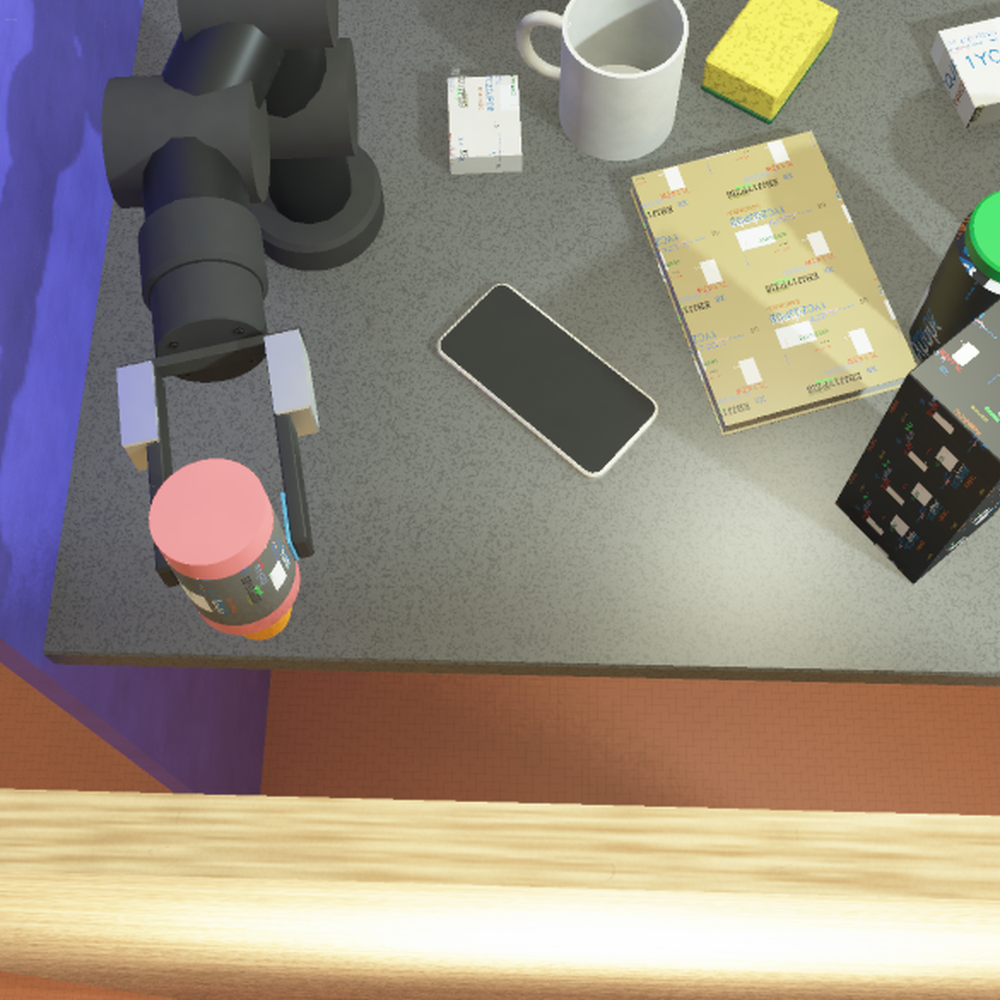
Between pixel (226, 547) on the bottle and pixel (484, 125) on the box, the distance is 20.2 in.
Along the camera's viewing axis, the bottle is 25.5 in out.
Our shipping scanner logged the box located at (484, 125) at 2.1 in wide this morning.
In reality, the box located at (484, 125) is 2.1 in wide.
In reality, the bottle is 2 in wide.
